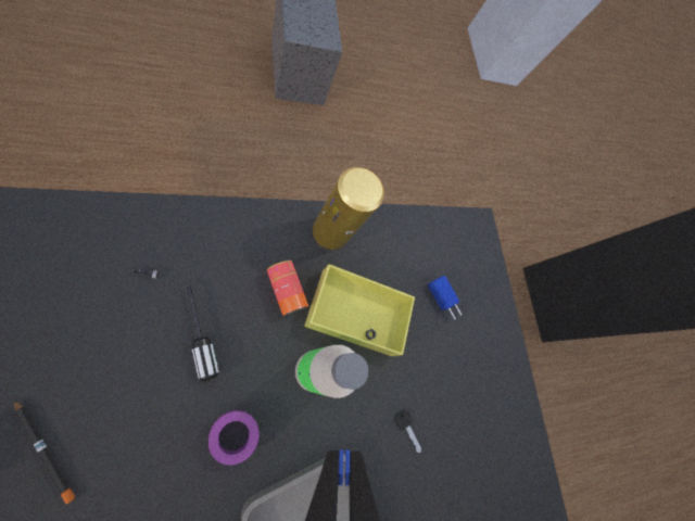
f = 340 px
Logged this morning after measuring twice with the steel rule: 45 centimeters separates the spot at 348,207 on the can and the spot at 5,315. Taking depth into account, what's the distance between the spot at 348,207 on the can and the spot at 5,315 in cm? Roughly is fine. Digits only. 45
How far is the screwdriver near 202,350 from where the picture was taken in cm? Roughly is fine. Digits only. 46
